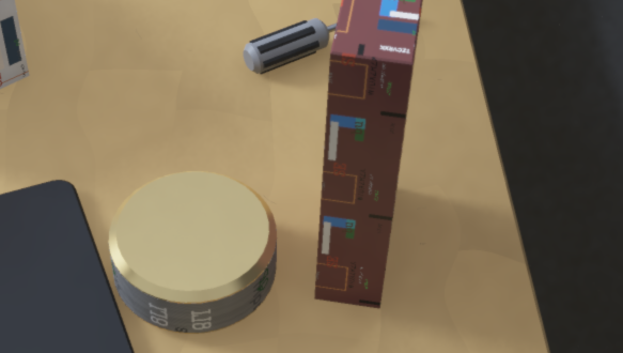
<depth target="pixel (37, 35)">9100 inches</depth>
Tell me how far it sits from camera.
That 9100 inches doesn't fit this picture. I'd estimate 29.3 inches.
